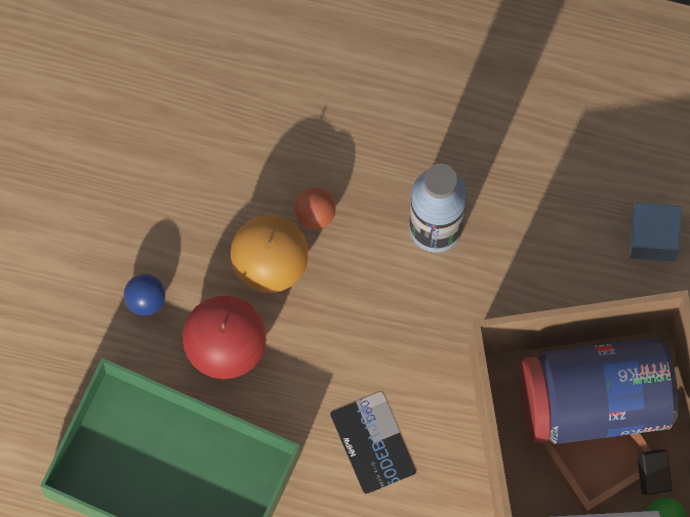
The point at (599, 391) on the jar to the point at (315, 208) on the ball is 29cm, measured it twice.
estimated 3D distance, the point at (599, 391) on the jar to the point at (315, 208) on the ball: 29cm
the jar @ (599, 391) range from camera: 310cm
